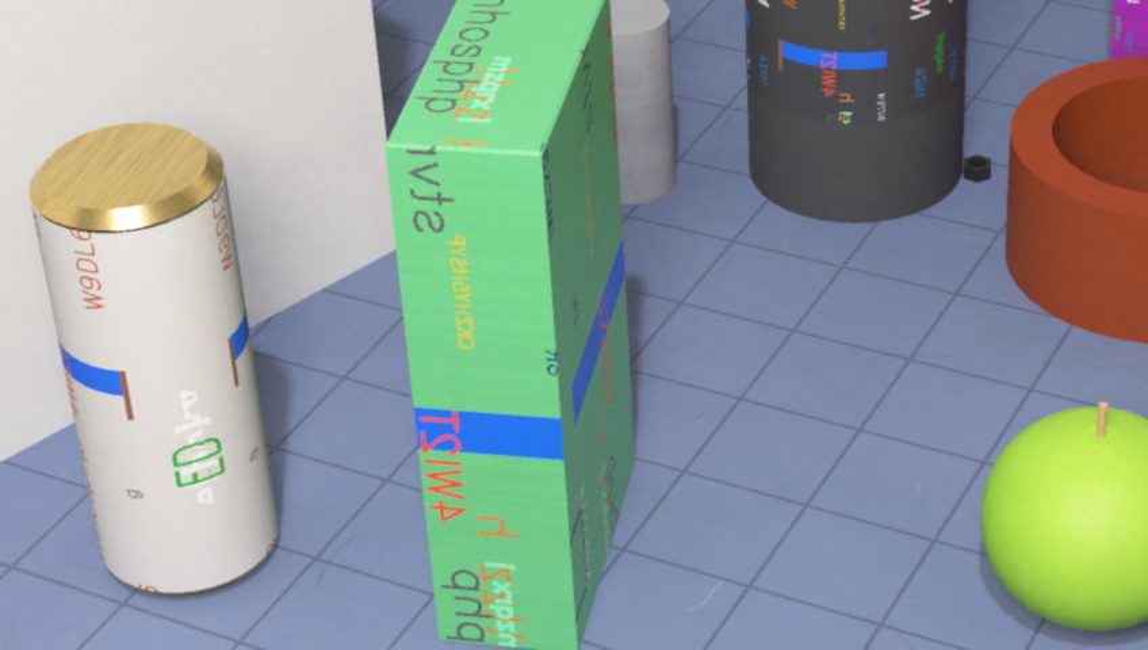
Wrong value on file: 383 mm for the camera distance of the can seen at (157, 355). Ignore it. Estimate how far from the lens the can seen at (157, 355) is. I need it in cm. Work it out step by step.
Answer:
Actual size ≈ 5.2 cm
Edge pixels: (66, 377), (250, 341)
Size in the image = √((250 - 66)² + (377 - 341)²) = 187 px
Focal length ≈ 2710 px
Distance = focal length · actual size / size in the image = 2710 · 5.2 / 187 = 75.4 cm
